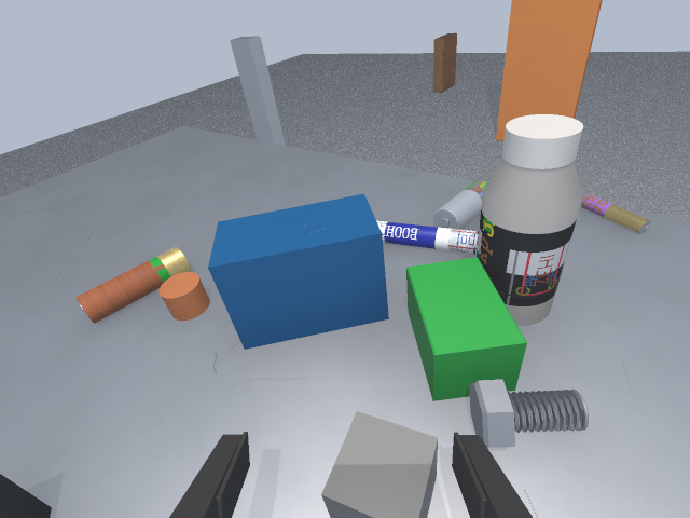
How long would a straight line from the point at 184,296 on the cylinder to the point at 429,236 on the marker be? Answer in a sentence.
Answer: A straight line from the point at 184,296 on the cylinder to the point at 429,236 on the marker would be 16.5cm long.
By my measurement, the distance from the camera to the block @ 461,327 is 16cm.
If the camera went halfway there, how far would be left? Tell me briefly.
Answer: That would be 8cm.
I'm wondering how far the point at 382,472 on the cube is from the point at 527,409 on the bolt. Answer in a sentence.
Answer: The Euclidean distance from the point at 527,409 on the bolt to the point at 382,472 on the cube measures 6.4cm.
